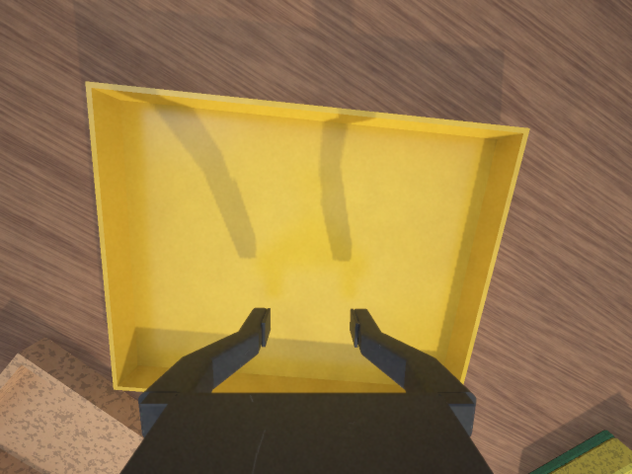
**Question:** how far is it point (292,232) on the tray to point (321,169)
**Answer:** Between point (292,232) on the tray and point (321,169), the distance is 2 in.

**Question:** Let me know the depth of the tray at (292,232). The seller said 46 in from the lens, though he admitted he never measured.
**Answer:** The distance from the camera to the tray at (292,232) is 7 in.

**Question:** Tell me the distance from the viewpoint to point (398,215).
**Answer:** The distance from the camera to point (398,215) is 7 in.

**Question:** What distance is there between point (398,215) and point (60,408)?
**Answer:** A string stretched from point (398,215) to point (60,408) would measure 12 in.

